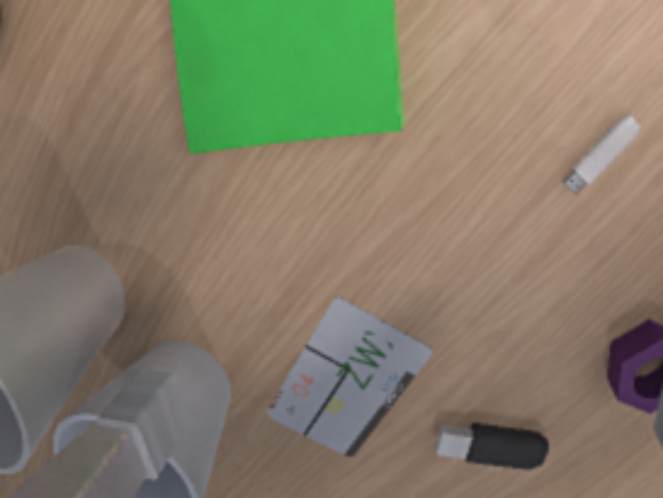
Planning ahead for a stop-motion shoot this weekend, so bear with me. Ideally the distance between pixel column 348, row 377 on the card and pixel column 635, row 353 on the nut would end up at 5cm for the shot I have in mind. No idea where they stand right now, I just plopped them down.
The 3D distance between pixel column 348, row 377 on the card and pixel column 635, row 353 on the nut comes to 14cm.
